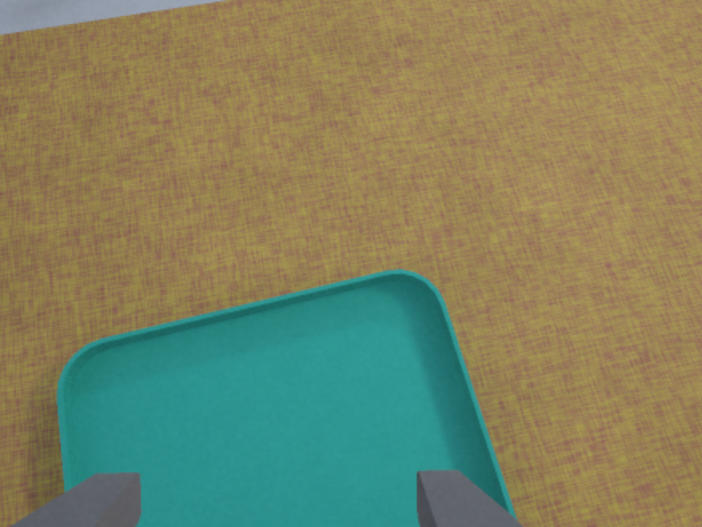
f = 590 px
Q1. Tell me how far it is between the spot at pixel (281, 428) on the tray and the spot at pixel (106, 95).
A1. 11.9 inches

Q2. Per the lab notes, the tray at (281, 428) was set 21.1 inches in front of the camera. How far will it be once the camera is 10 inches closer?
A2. 11.1 inches

